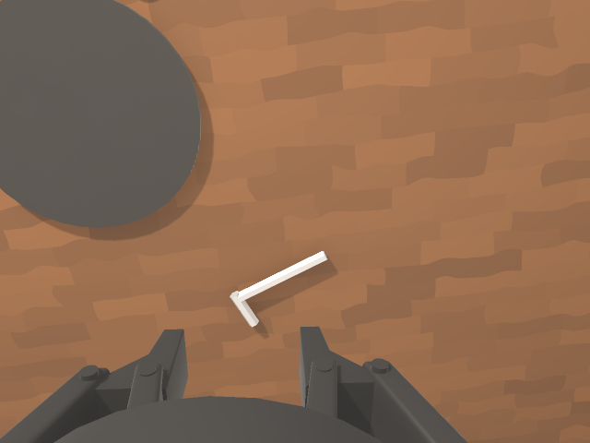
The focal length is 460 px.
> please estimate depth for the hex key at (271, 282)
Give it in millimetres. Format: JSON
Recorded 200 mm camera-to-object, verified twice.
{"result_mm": 200}
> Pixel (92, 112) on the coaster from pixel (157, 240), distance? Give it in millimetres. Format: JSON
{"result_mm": 57}
